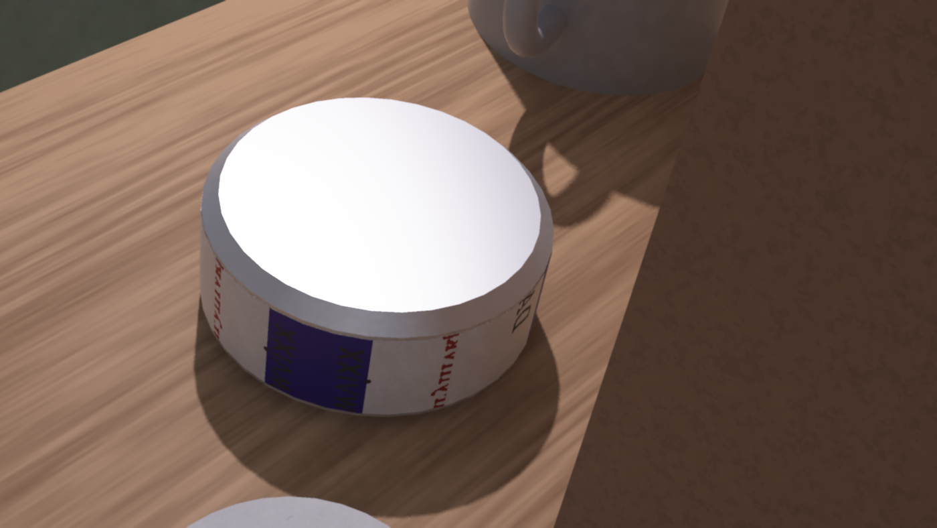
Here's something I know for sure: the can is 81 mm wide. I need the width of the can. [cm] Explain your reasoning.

True size ≈ 8.1 cm, as given
No estimate is needed, so the answer is 8.1 cm.
